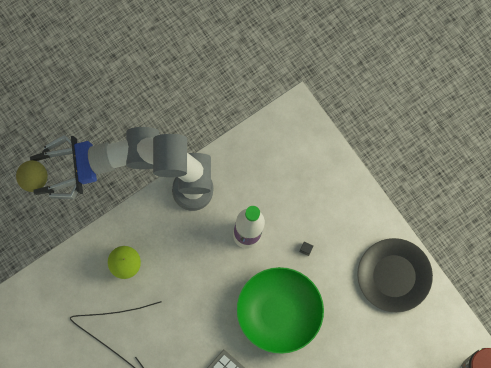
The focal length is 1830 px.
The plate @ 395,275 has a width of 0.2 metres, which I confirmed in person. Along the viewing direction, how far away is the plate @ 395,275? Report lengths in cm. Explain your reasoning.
Real size = 20.0 cm, as given
Endpoints: (357, 275), (432, 275)
Size in the image = 432 - 357 = 75 px
Depth = focal length × real size / size in the image = 1830 × 20.0 / 75 = 488.0 cm
